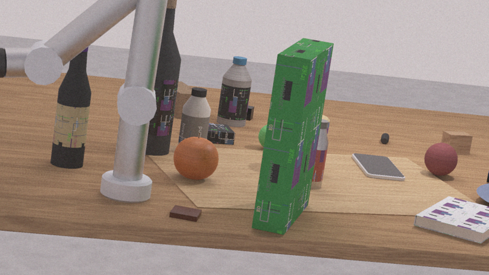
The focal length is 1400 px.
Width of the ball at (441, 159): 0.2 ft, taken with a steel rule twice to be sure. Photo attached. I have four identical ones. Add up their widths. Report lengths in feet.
0.8
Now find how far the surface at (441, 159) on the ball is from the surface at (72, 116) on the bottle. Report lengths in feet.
2.4
